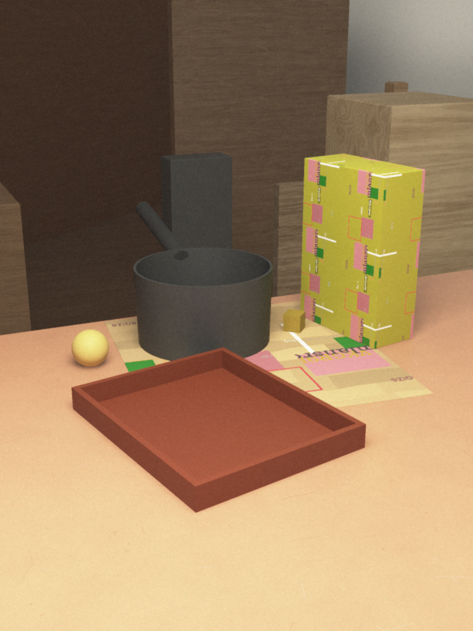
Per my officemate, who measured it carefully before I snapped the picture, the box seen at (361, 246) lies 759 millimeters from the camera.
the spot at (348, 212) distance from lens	764 millimeters.
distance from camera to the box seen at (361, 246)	759 millimeters.
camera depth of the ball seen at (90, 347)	716 millimeters.
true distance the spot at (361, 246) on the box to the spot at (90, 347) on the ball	258 millimeters.
